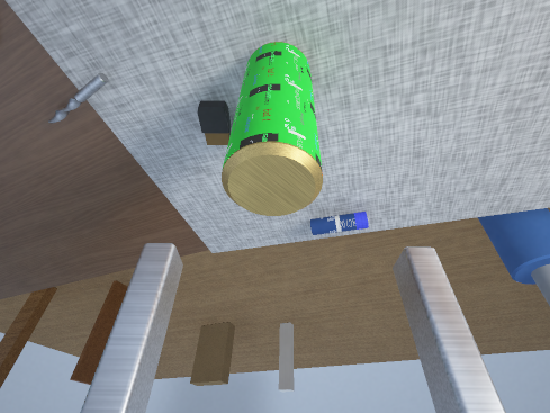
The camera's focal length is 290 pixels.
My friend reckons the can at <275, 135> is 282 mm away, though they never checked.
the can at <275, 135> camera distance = 136 mm.
